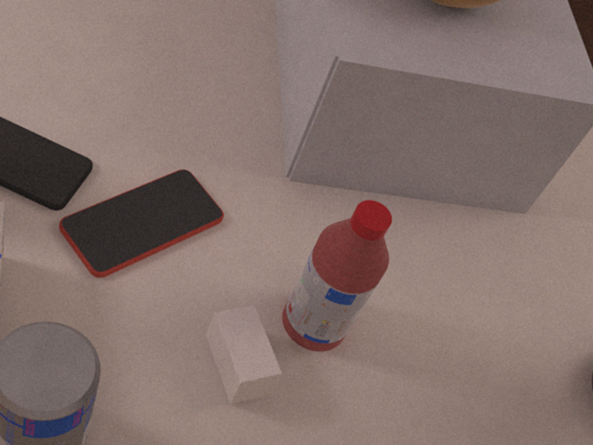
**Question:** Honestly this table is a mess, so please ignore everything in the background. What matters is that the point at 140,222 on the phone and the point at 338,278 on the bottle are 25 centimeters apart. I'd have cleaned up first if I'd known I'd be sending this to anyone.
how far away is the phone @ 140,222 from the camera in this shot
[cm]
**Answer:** 96 centimeters.

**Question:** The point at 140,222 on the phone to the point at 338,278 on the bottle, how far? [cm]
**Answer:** 25 centimeters.

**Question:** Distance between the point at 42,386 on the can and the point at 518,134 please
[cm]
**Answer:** 61 centimeters.

